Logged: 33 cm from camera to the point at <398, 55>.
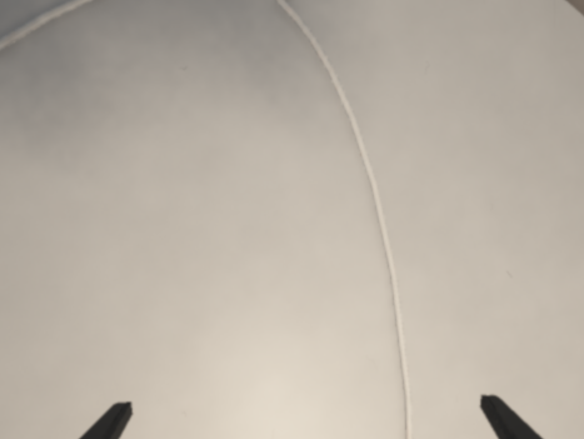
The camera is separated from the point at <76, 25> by 29.6 cm.
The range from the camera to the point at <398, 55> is 33 cm.
